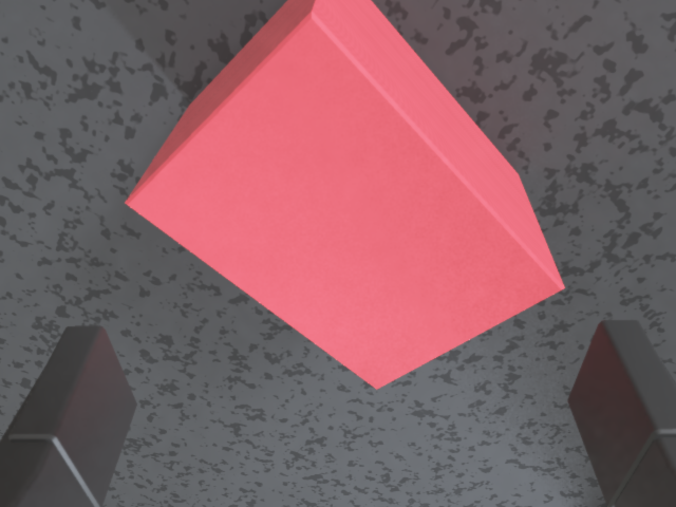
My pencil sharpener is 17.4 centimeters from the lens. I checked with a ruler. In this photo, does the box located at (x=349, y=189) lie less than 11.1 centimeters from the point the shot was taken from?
no
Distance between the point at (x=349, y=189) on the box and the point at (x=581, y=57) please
9.7 centimeters
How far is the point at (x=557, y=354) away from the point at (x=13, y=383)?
28.1 centimeters
